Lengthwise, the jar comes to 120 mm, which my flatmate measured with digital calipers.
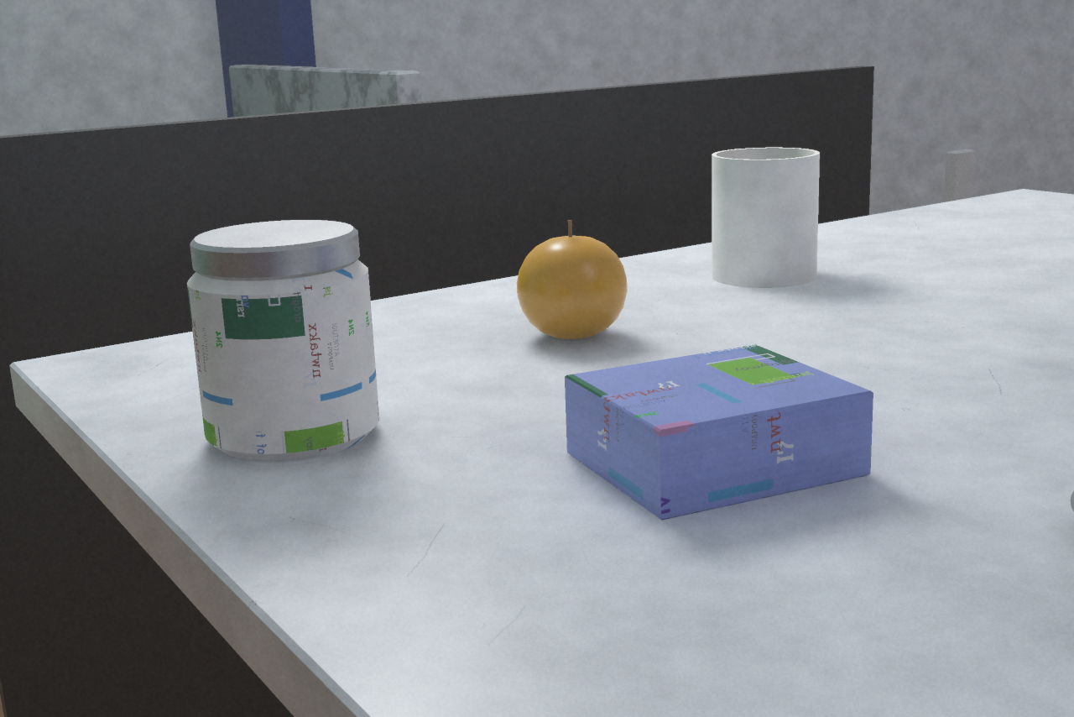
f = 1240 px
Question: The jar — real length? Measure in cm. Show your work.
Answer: True size = 12.0 cm (from the question)
Answer: 12.0 cm
